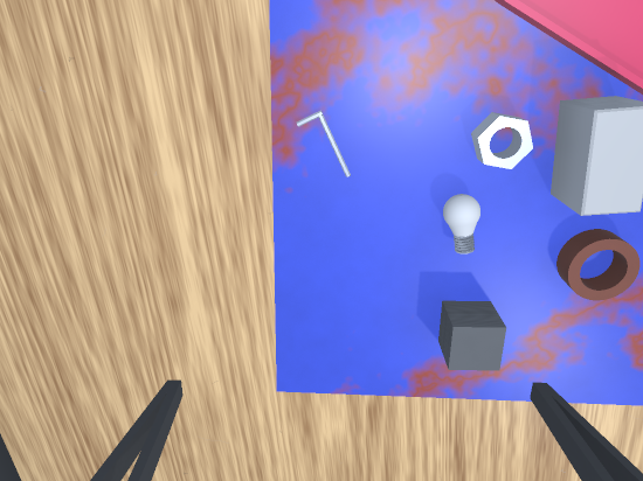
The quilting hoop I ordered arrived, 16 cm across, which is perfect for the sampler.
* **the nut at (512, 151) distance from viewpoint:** 32.9 cm
